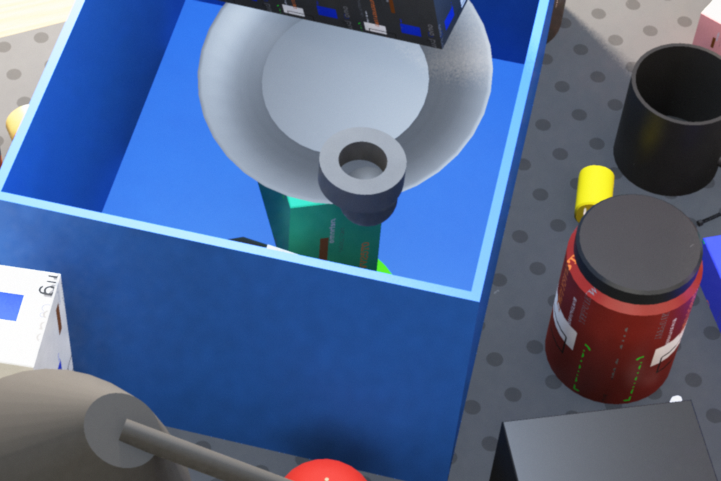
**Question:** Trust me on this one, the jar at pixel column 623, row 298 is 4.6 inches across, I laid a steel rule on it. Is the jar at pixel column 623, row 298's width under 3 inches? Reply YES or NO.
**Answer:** NO.

